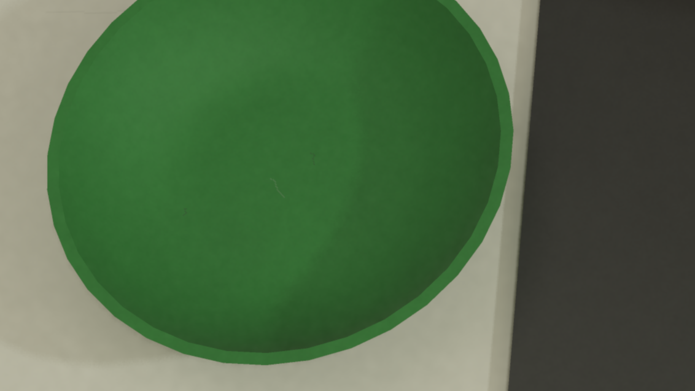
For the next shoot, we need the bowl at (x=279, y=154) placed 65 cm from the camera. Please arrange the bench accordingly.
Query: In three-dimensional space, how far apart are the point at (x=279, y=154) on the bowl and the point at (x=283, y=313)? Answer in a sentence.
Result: The distance is about 4 cm.
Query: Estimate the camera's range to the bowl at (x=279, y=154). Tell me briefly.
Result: Estimated at 47 cm.
